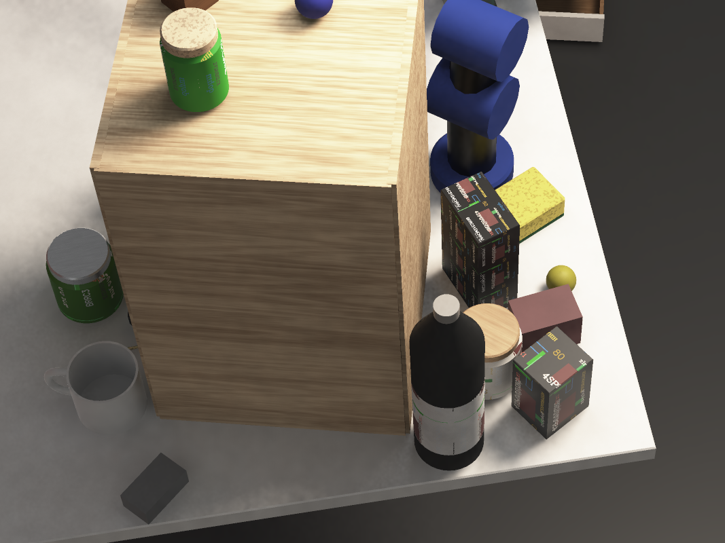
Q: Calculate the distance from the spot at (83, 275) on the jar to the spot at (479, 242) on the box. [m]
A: 0.51
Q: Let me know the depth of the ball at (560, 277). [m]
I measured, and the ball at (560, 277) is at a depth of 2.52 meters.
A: 2.52
